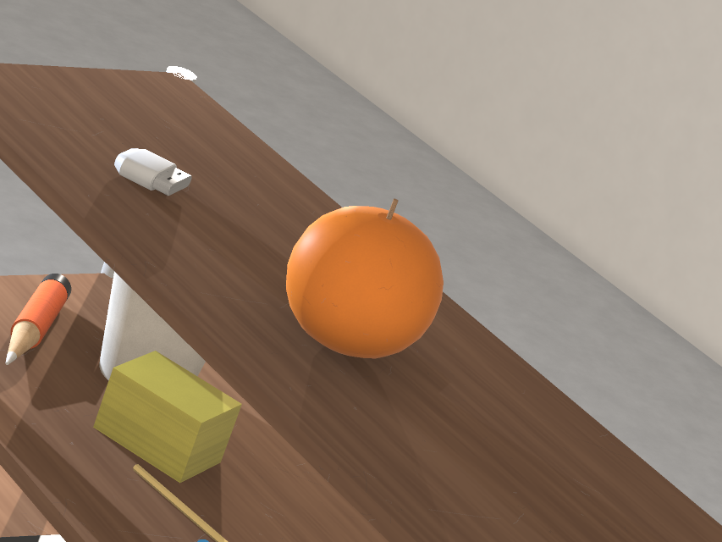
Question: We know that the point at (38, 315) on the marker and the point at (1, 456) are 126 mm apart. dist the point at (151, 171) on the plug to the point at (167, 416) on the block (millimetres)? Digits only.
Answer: 133

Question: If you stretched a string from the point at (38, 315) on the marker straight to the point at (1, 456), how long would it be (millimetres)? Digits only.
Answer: 126

